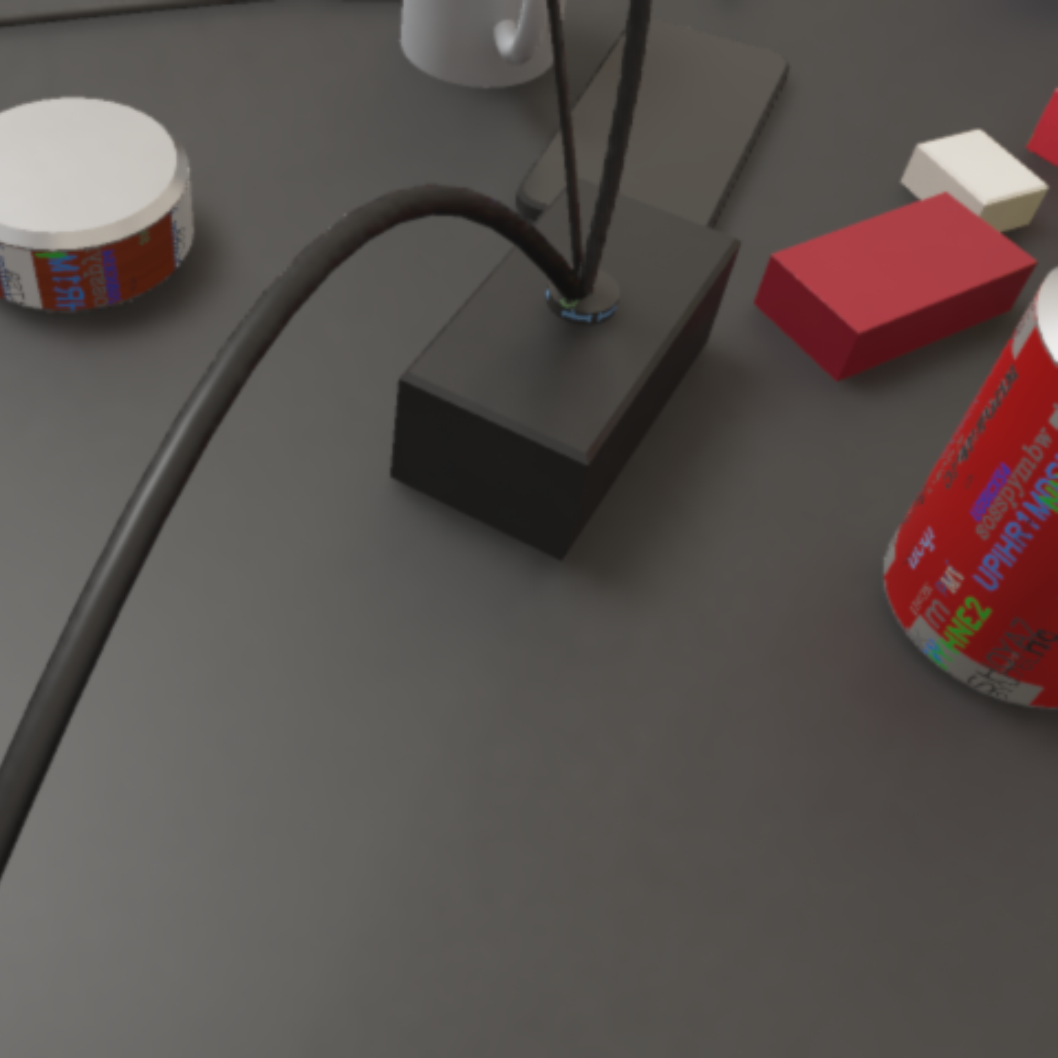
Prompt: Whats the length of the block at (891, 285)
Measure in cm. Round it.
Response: 9cm

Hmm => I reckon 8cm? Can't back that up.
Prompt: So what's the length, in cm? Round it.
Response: 9cm

